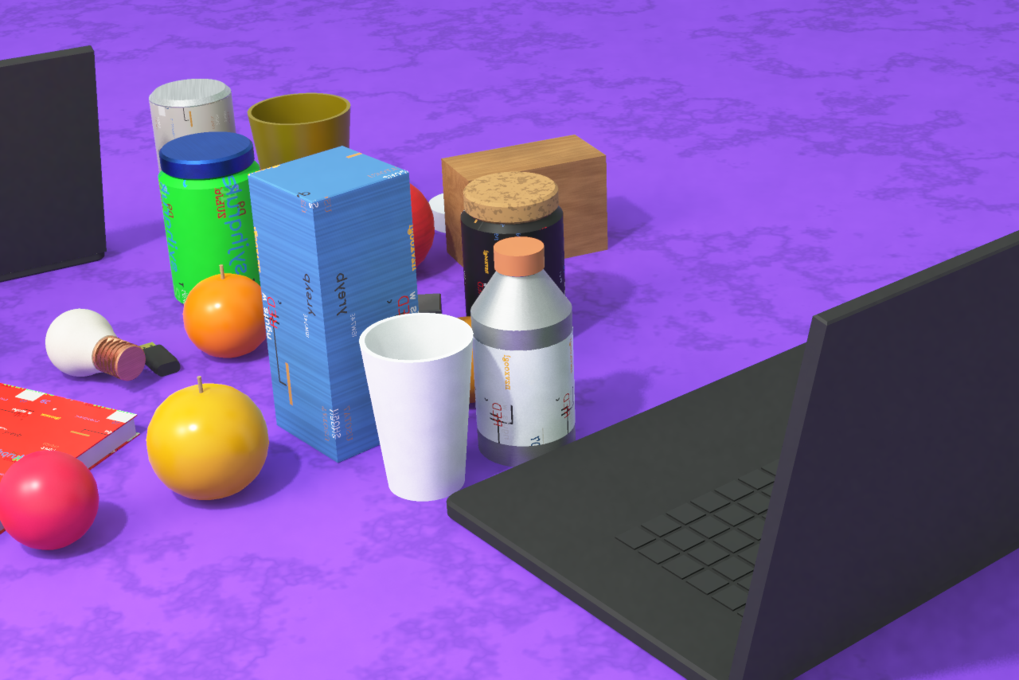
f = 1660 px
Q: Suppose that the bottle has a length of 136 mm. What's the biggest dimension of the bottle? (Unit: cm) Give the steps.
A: Actual span = 13.6 cm (from the question)
No estimate is needed, so the answer is 13.6 cm.
